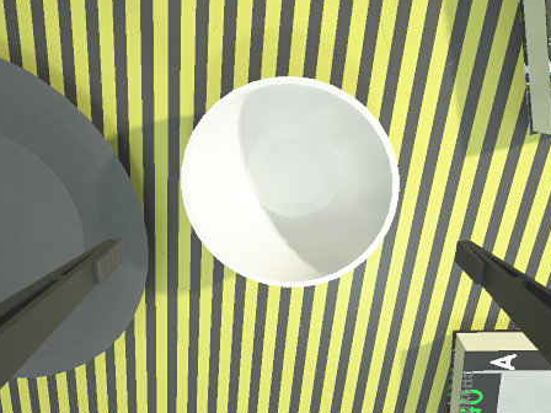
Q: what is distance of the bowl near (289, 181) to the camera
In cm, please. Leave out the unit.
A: 21.8
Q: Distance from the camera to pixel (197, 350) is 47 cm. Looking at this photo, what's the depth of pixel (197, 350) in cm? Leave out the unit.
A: 47
